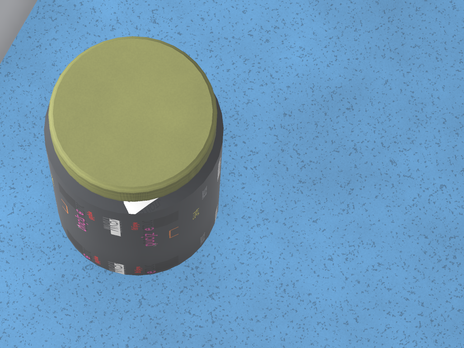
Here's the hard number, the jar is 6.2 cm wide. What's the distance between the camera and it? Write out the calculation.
Real span: about 6.2 cm (given)
Edges: (46, 150), (221, 161)
Apparent span = sqrt((221 - 46)^2 + (161 - 150)^2) = 175 px
Focal length: about 1810 px
Distance from the camera = focal length * real span / apparent span = 1810 * 6.2 / 175 = 64.1 cm
